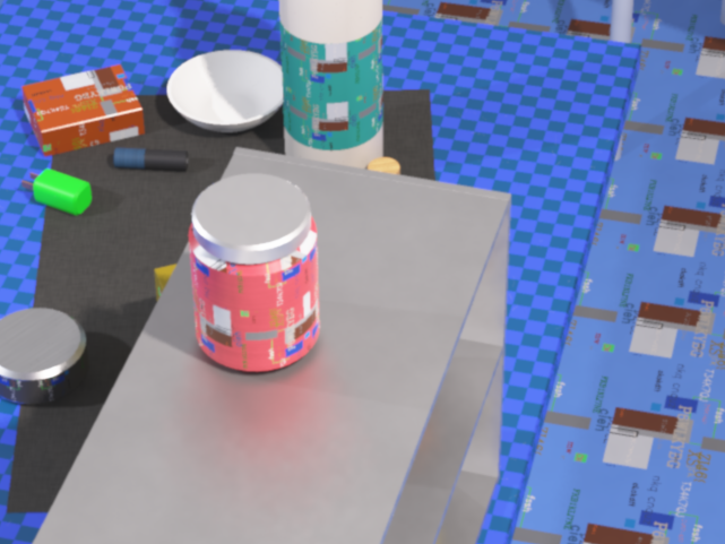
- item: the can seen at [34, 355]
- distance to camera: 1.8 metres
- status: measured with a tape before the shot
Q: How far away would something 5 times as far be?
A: That comes to 9 metres.
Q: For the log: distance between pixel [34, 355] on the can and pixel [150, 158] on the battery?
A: I get 0.3 metres.
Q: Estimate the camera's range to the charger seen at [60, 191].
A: It's 2 metres away.
